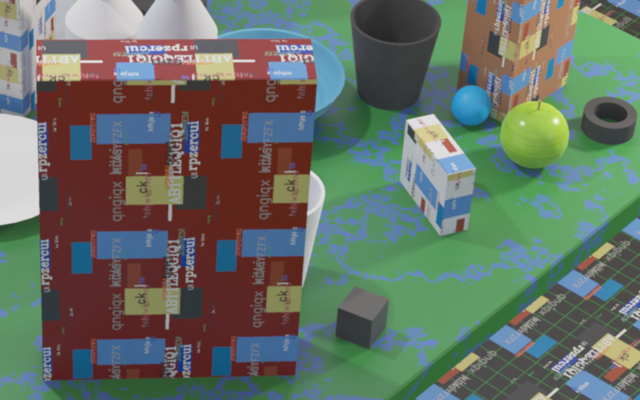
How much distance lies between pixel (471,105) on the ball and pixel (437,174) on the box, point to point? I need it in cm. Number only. 15
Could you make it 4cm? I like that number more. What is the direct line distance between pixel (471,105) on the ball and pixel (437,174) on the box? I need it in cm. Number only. 15
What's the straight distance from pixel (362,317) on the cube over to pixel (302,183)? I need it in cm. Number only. 18
